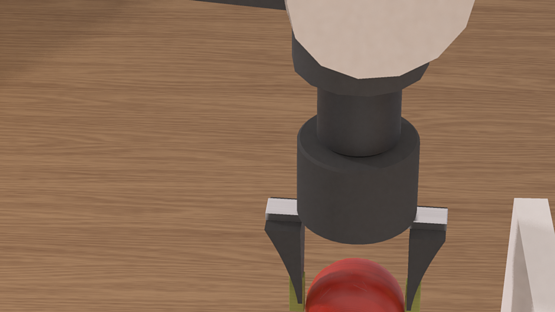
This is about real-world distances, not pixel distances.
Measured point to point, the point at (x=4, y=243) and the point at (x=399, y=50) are 84.5 inches apart.
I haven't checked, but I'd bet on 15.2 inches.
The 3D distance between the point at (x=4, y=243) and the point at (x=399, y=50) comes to 84.5 inches.
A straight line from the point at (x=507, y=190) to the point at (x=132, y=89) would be 29.2 inches long.
